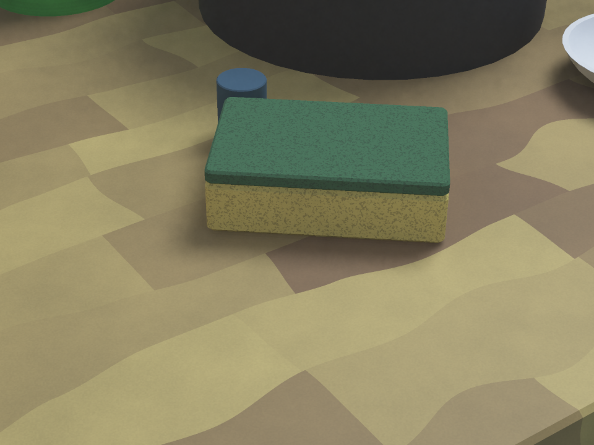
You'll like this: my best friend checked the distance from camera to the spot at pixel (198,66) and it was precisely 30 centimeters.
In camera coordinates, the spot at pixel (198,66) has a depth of 30 centimeters.
